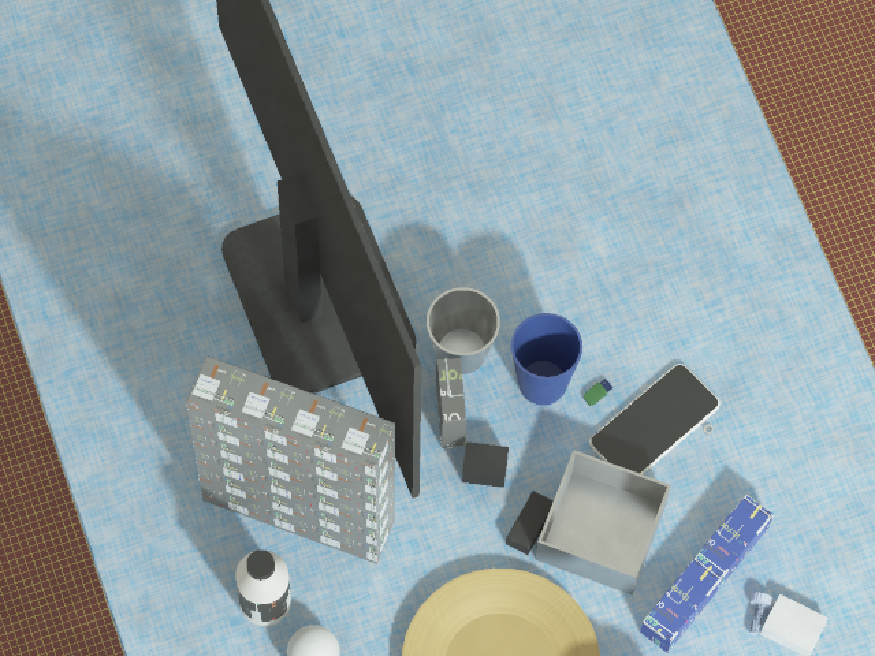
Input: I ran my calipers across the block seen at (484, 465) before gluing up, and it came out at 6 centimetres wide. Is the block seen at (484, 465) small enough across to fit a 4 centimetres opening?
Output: no
